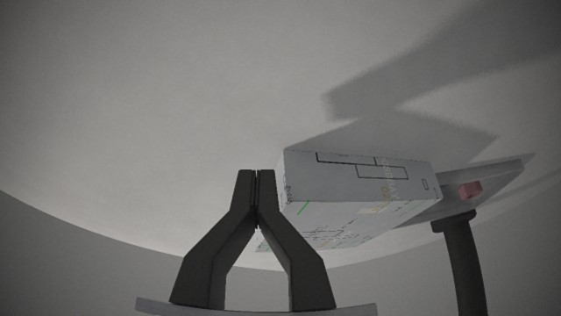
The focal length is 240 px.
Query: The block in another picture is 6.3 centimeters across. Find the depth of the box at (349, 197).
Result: About 12.8 centimeters.
